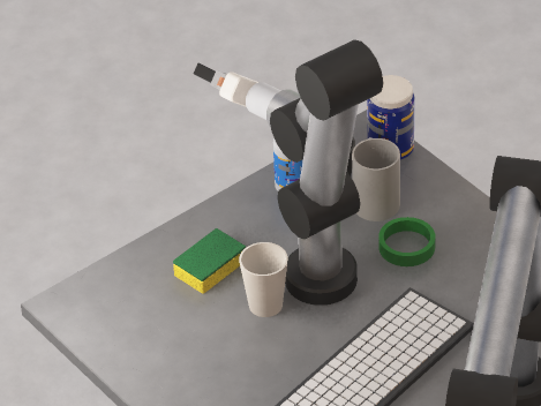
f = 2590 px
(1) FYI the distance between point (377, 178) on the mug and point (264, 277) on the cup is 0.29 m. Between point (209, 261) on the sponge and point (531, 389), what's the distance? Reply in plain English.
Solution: Straight line: 0.57 m.
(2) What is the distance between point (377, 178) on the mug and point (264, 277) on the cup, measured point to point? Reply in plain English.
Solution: 0.29 m
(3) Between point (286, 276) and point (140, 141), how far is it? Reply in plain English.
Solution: I get 1.45 m.
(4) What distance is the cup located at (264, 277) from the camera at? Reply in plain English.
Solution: It's 4.01 m away.
